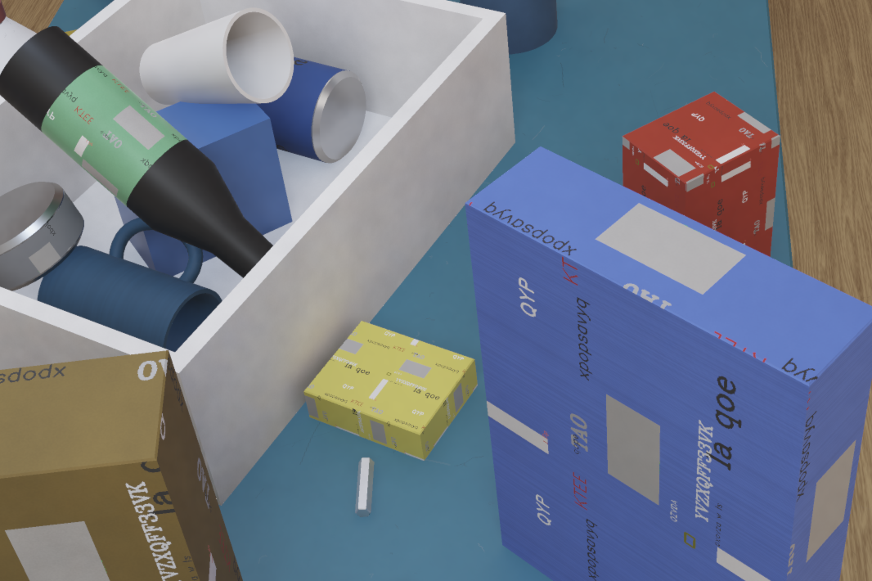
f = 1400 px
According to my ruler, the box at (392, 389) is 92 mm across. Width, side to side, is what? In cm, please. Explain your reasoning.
Physical size: about 9.2 cm (as stated)
No estimate is needed, so the answer is 9.2 cm.
